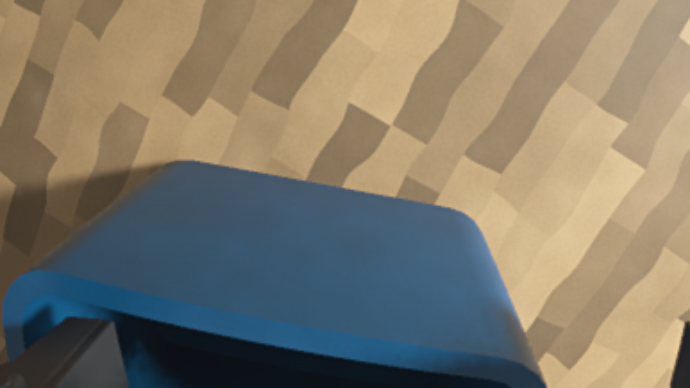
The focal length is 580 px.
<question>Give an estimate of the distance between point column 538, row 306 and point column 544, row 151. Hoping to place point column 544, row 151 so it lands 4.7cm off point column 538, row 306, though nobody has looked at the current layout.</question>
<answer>around 5.3cm</answer>
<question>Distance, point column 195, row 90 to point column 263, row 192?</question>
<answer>around 4cm</answer>
